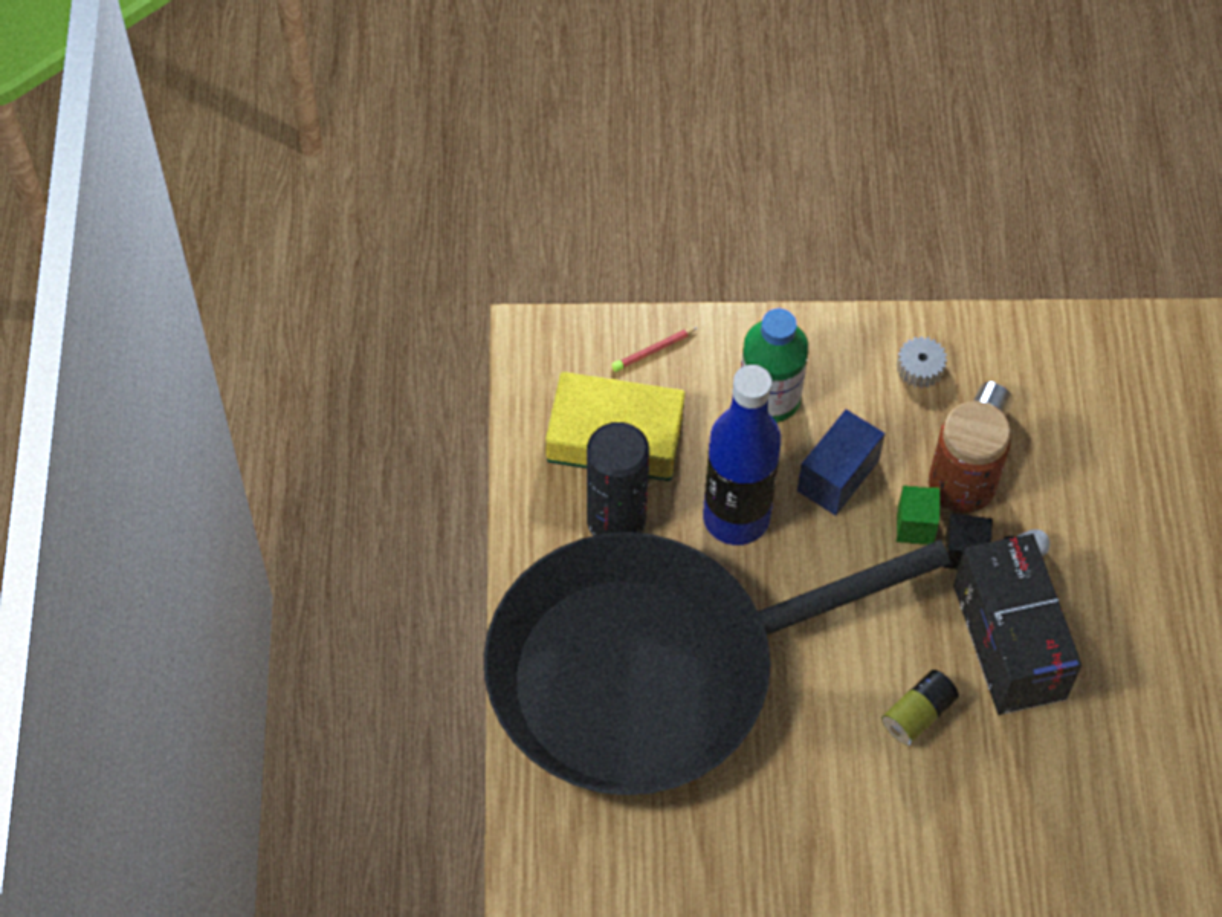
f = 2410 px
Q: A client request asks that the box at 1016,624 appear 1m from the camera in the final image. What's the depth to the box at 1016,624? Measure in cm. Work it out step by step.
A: Physical size ≈ 14.2 cm
Edge pixels: (989, 543), (1044, 703)
Size in the image = √((1044 − 989)² + (703 − 543)²) = 169 px
Depth = focal length × physical size ÷ size in the image = 2410 × 14.2 ÷ 169 = 202.5 cm
